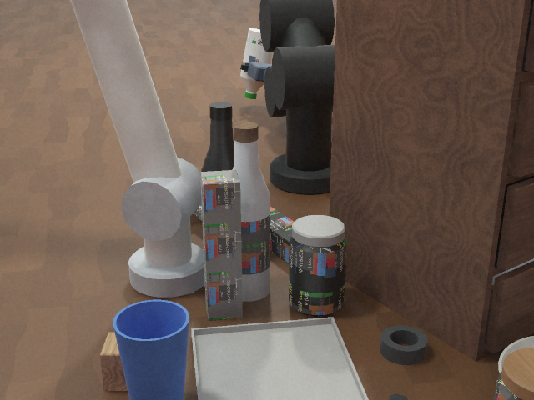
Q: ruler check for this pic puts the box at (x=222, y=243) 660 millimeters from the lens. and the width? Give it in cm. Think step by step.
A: Depth = 66.0 cm (your figure)
Edges: (204, 246), (240, 244)
Apparent size = √((240 − 204)² + (246 − 244)²) = 36 px
Focal length ≈ 730 px
Physical size = depth × apparent size / focal length = 66.0 × 36 / 730 = 3.3 cm
